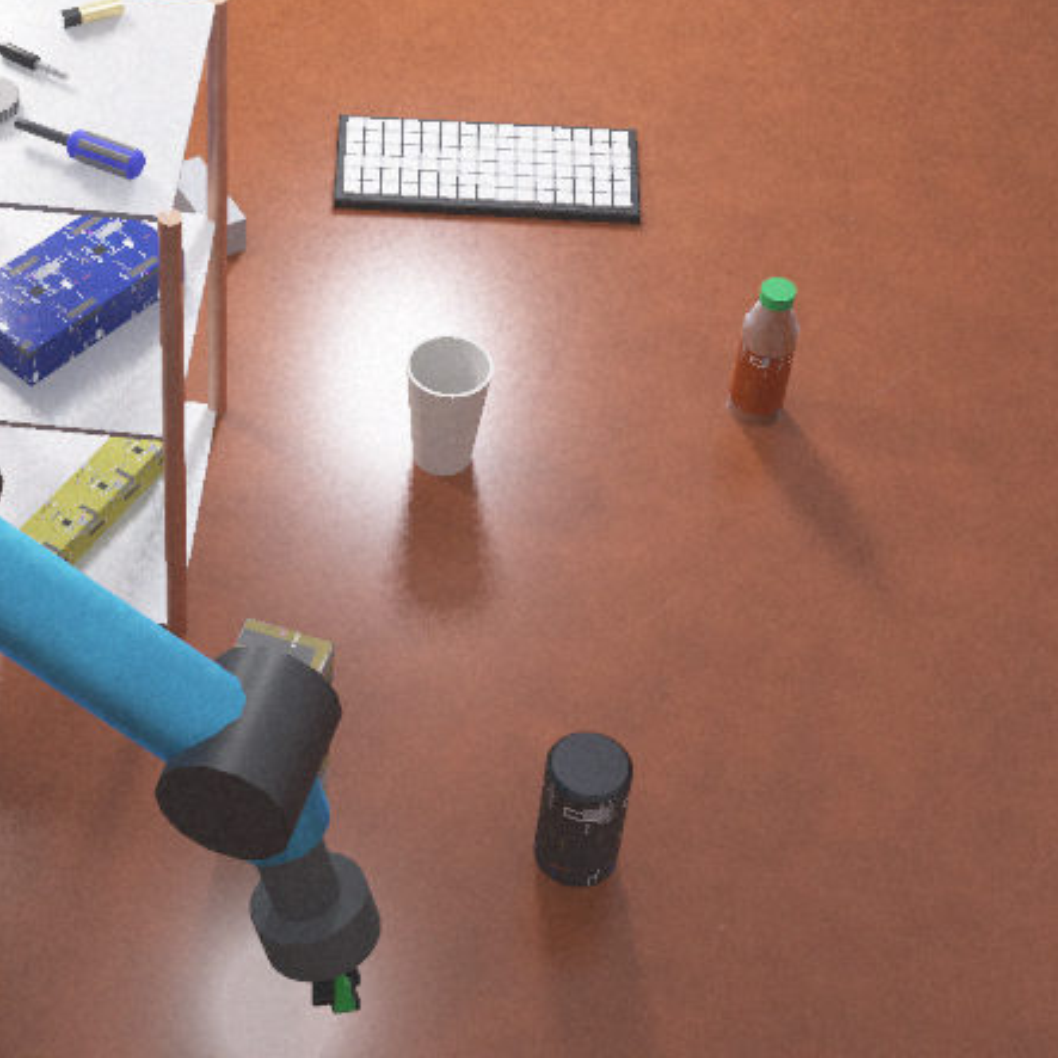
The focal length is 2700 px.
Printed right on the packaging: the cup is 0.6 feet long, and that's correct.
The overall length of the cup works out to 0.6 feet.
